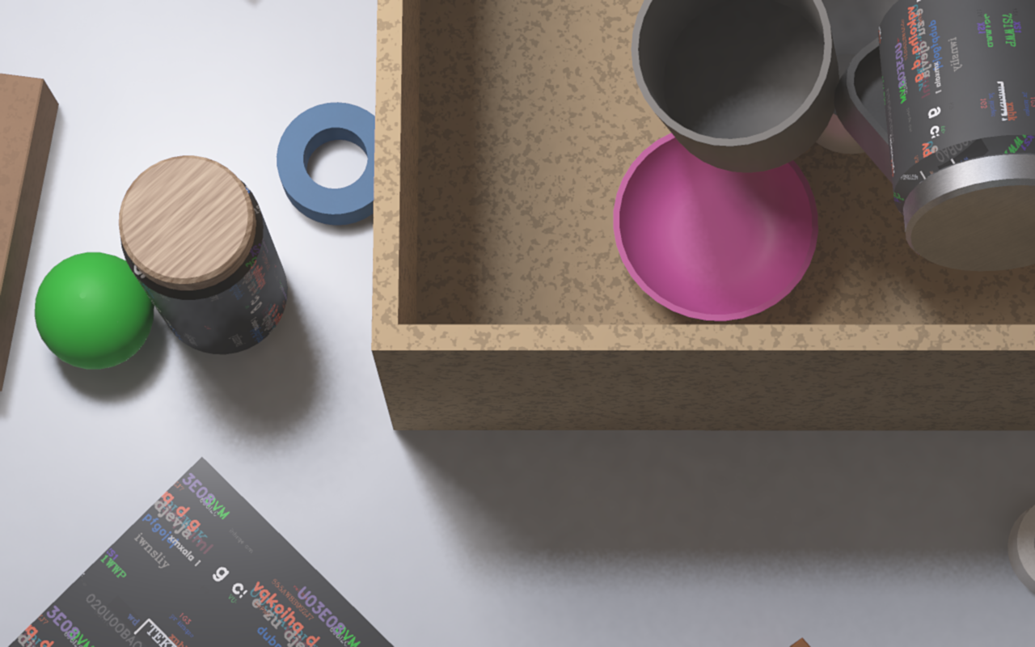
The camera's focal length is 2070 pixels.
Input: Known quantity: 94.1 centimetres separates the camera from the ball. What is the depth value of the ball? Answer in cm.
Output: 94.1cm
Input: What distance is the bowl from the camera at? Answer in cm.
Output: 100.1cm
